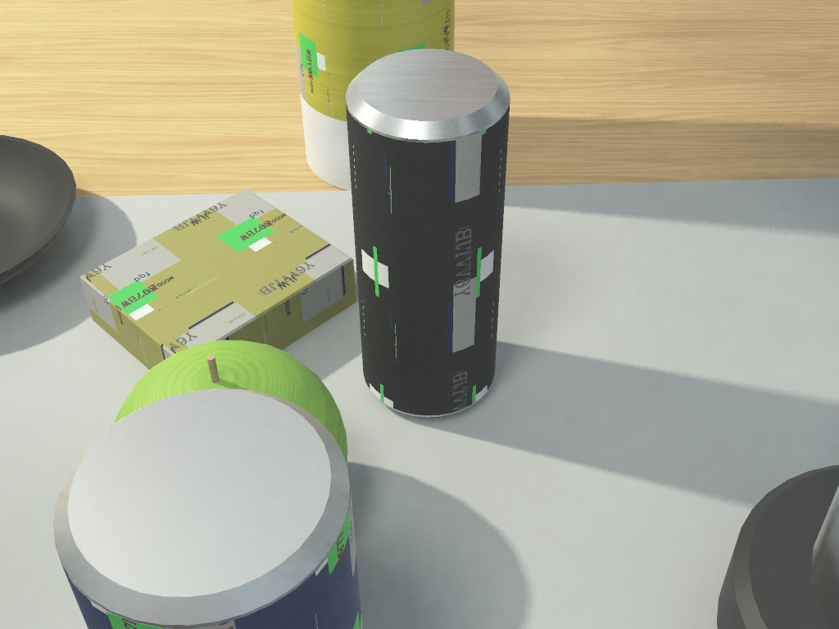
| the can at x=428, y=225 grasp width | 2 inches |
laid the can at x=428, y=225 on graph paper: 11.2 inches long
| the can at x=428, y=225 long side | 11.2 inches |
